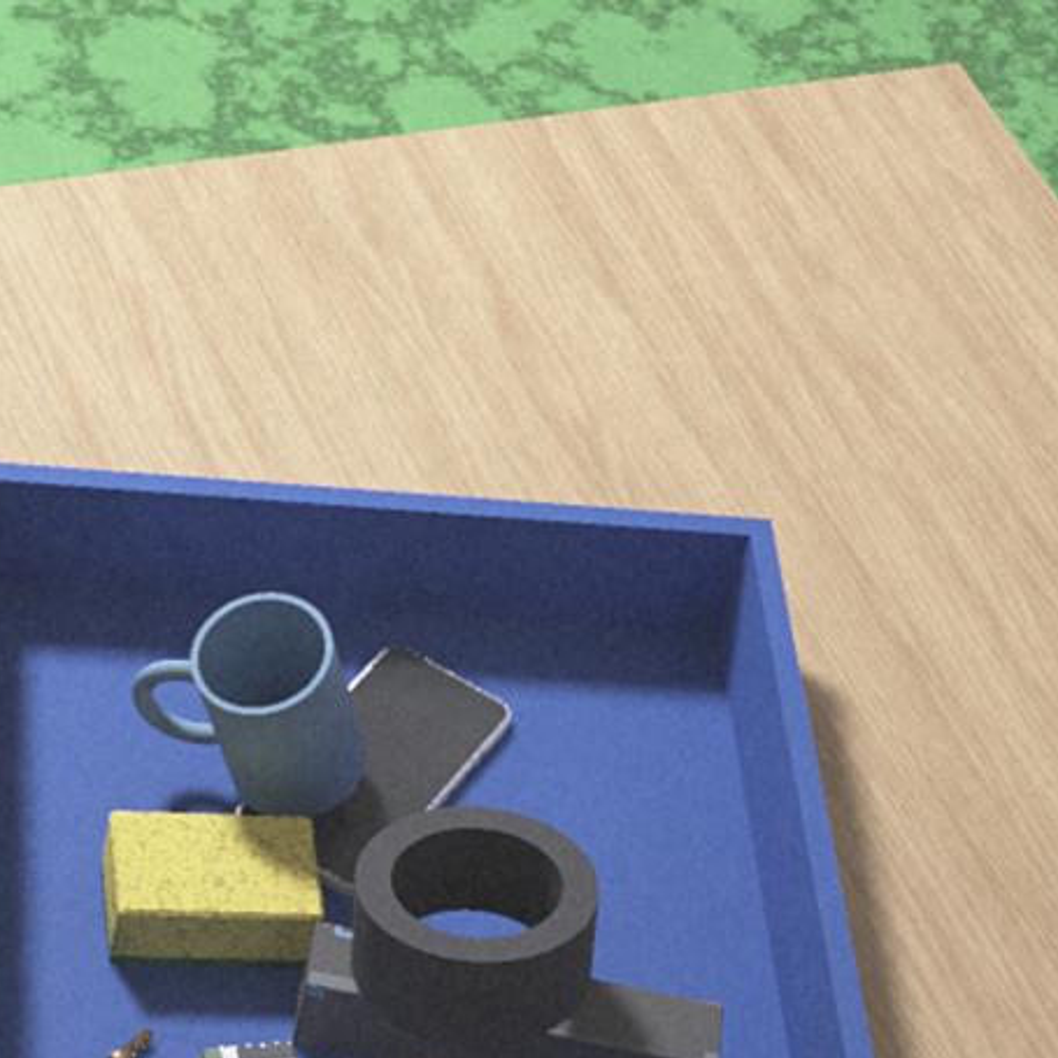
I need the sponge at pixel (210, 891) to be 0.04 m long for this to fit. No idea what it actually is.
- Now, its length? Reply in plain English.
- 0.1 m.
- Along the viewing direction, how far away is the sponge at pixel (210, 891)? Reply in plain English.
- Around 1.84 m.
